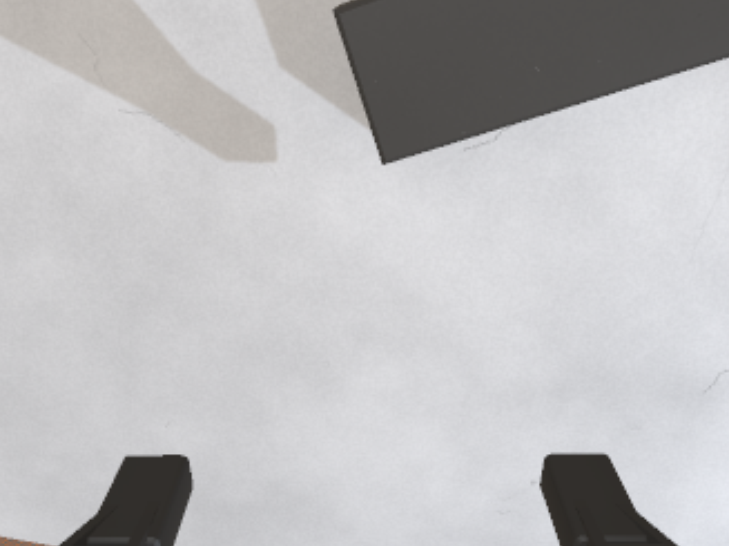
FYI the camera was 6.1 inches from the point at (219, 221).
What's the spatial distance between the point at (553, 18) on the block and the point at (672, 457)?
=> around 5.3 inches
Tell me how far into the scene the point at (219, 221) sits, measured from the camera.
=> 6.1 inches
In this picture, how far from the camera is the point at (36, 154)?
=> around 5.9 inches
